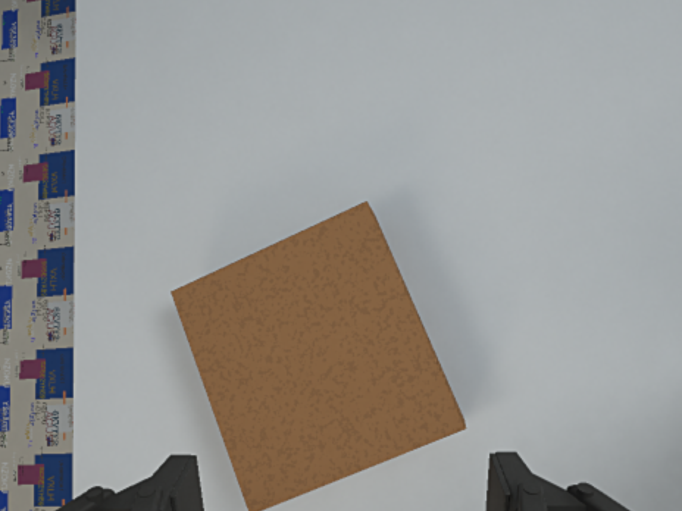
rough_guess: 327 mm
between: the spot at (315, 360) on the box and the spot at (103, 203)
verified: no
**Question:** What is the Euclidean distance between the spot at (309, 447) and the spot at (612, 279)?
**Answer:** About 236 mm.

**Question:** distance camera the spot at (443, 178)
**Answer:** About 382 mm.

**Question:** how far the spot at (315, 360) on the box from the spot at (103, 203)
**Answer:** About 235 mm.

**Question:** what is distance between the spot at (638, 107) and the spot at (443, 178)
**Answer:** About 145 mm.

